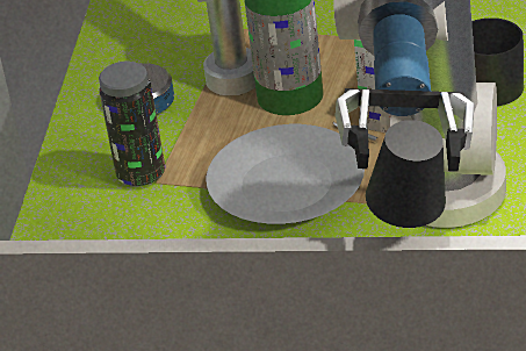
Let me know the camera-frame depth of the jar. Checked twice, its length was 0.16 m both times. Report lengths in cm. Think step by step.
True size = 16.0 cm (as stated)
Edges: (120, 61), (143, 185)
Size in the image = √((143 - 120)² + (185 - 61)²) = 126 px
Focal length ≈ 1750 px
Depth = focal length · true size / size in the image = 1750 · 16.0 / 126 = 222.2 cm
